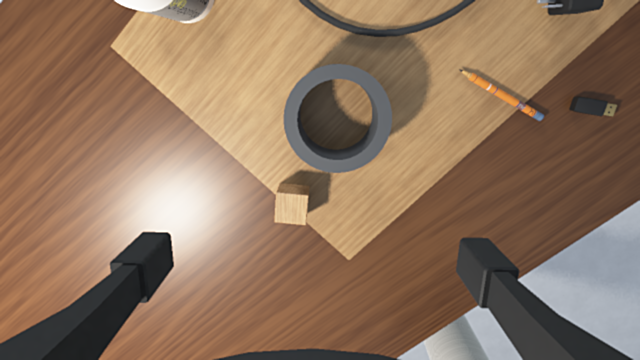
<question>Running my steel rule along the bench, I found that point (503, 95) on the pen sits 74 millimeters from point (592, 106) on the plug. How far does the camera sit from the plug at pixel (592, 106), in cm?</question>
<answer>31.9 cm from the camera.</answer>
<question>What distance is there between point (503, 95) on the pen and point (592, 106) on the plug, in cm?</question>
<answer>7.4 cm</answer>
